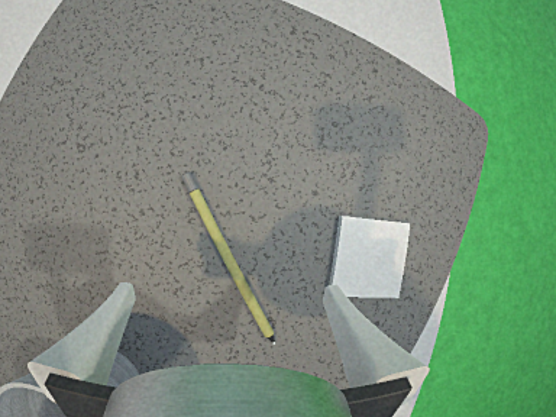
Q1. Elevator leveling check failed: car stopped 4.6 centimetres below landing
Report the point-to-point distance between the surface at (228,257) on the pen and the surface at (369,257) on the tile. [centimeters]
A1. 10.4

